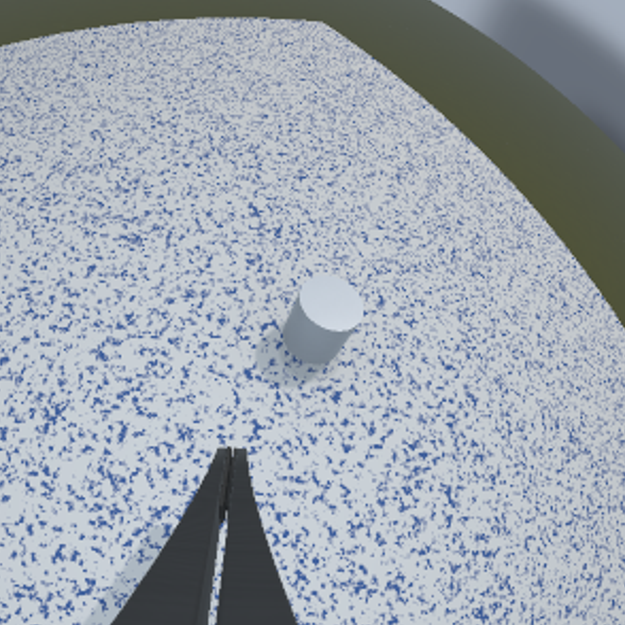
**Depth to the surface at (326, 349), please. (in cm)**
20.7 centimeters

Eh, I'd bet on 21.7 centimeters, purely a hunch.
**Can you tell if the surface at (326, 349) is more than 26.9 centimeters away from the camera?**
no

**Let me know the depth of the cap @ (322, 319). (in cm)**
19.5 centimeters

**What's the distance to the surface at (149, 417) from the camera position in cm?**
17.8 centimeters

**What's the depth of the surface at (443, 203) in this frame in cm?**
33.9 centimeters

